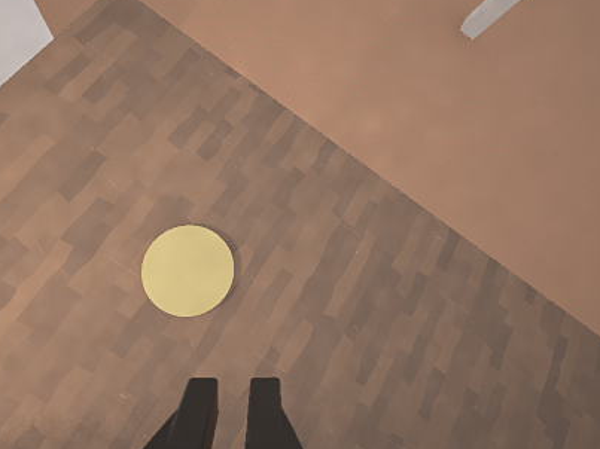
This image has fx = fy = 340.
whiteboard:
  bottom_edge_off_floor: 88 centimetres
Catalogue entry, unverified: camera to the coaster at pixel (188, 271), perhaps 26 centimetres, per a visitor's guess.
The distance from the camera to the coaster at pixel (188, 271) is 37 centimetres.
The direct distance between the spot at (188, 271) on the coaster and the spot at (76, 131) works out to 20 centimetres.
